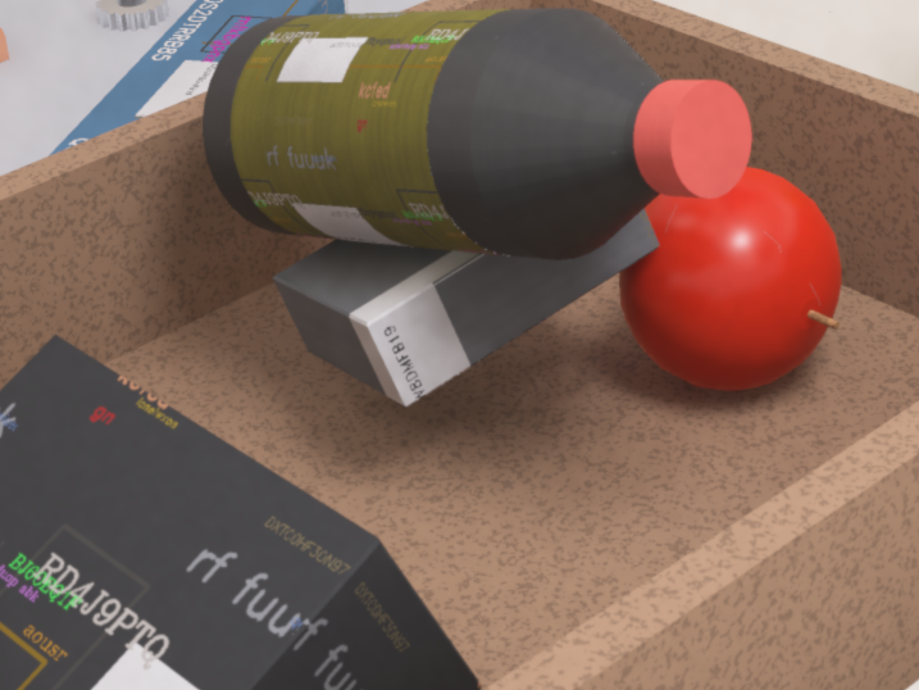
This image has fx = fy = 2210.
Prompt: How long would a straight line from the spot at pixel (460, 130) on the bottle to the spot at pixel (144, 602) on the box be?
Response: 15.8 cm

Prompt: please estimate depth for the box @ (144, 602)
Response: 49.5 cm

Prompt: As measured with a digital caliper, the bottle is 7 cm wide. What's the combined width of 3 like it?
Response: 21 cm

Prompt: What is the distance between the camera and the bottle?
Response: 62 cm

